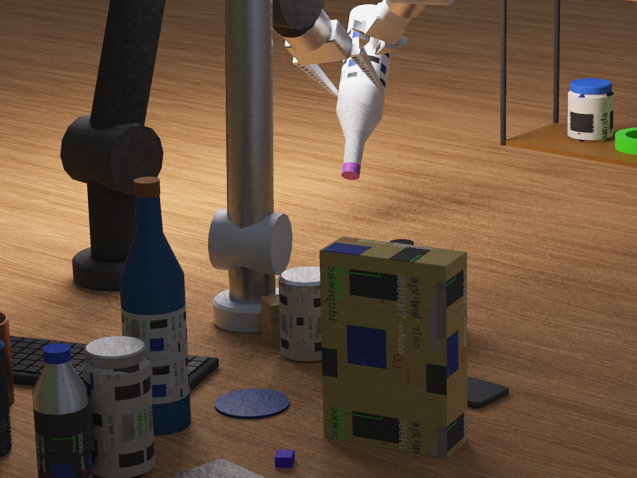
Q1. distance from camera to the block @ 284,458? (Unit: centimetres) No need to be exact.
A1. The block @ 284,458 sits about 218 centimetres away.

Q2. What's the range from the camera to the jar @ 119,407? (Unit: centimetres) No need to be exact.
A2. Roughly 213 centimetres.

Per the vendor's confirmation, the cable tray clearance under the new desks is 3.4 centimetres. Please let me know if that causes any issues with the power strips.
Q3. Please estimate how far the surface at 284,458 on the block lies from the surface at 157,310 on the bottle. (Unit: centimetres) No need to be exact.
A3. My estimate is 23 centimetres.

